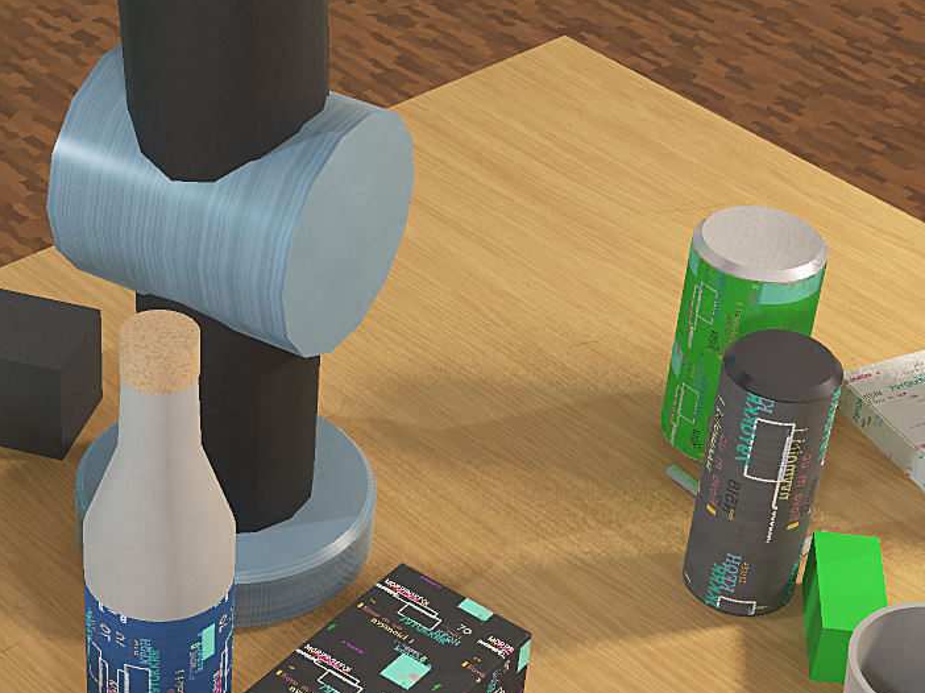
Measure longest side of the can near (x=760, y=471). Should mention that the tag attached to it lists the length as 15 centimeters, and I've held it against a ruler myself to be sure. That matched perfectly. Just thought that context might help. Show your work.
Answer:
Actual span = 15.0 cm (from the question)
There's nothing to calculate: the length is 15.0 cm.
